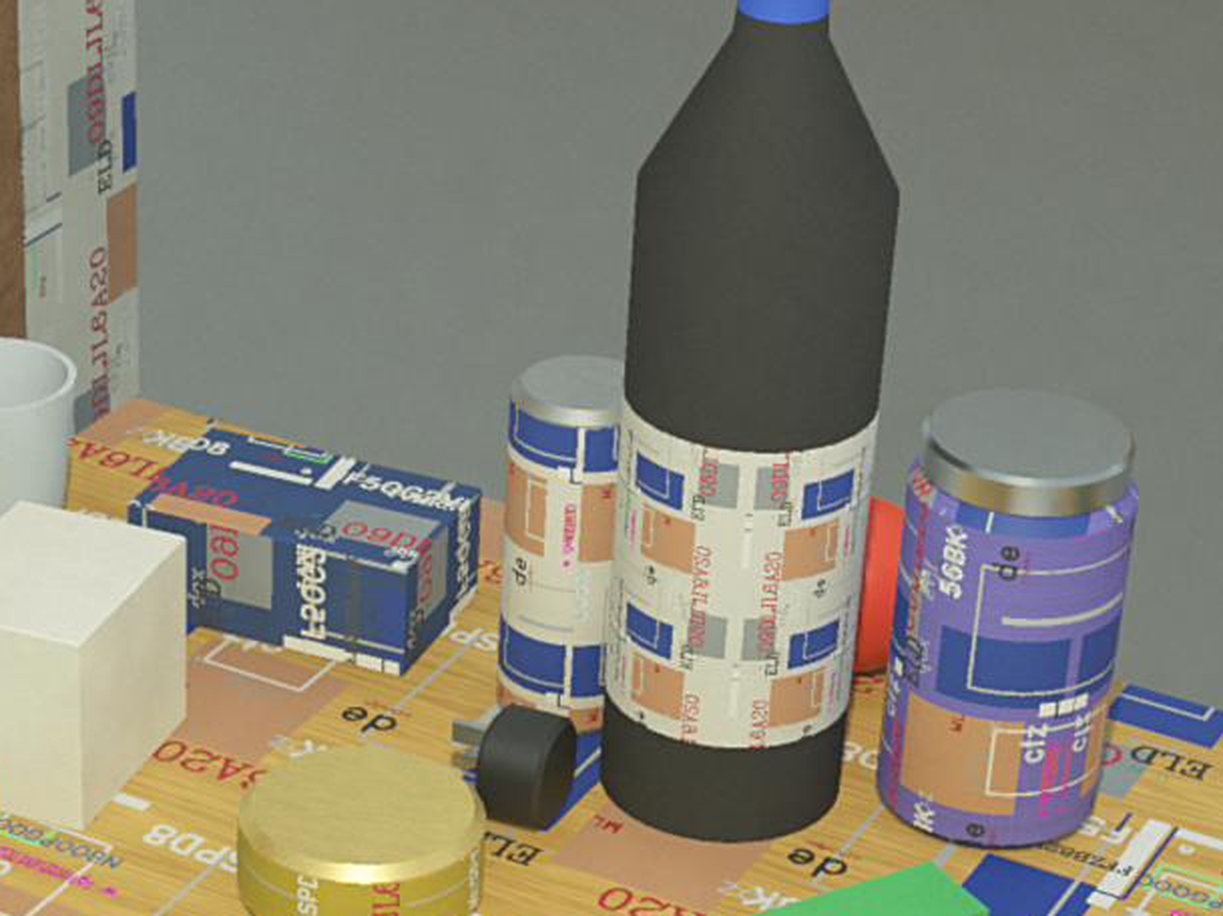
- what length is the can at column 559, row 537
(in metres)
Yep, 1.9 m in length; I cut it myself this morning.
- About 0.13 m, going by the photo. Is 1.9 m a typo?
